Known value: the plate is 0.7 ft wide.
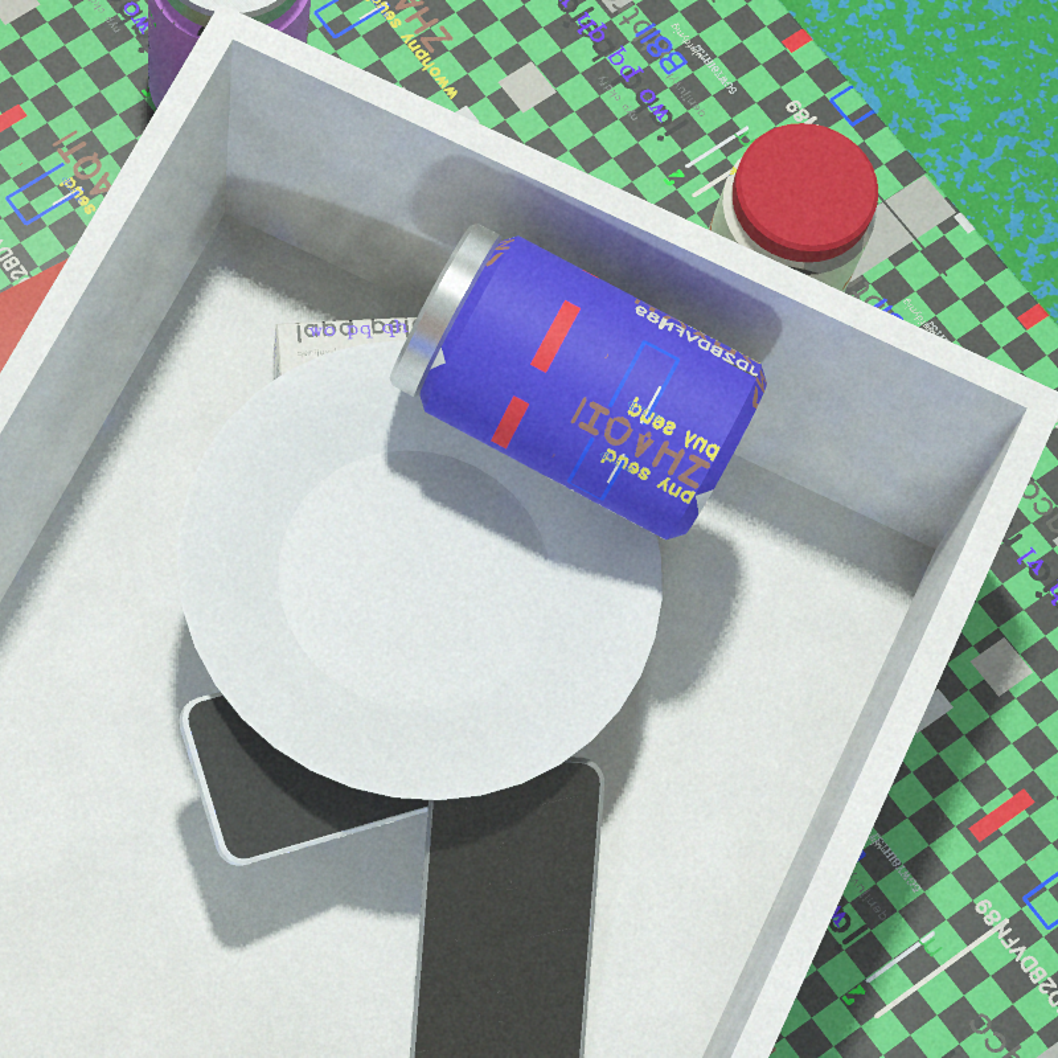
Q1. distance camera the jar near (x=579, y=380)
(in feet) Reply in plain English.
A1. Depth: 4.4 ft.

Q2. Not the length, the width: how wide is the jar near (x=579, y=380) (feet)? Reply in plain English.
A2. 0.3 ft wide.

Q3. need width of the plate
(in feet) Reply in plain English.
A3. 0.7 ft

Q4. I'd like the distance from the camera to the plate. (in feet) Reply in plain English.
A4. Depth: 4.7 ft.

